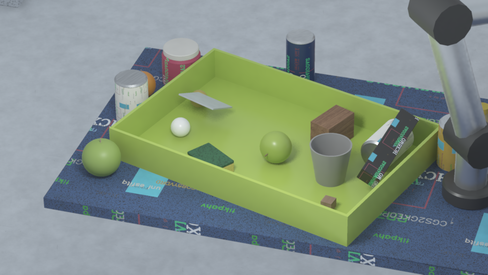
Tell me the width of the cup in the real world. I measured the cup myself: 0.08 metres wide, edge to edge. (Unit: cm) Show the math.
True size ≈ 8.0 cm (your figure)
So the width is 8.0 cm.
